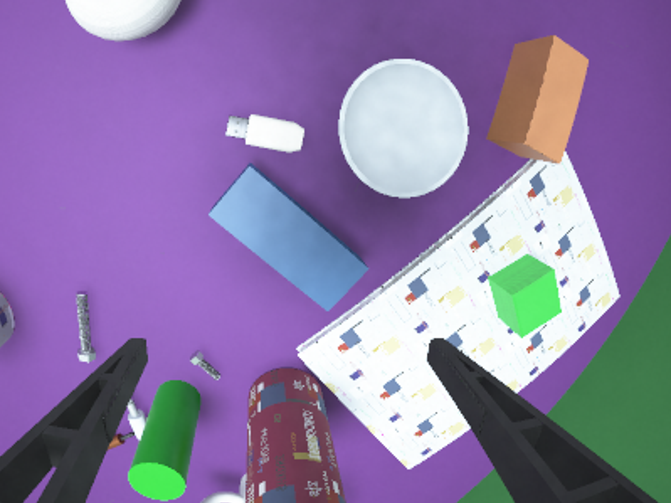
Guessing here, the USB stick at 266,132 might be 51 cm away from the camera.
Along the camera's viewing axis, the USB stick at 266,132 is 23.5 cm out.
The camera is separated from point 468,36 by 24.8 cm.
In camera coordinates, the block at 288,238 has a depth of 24.3 cm.
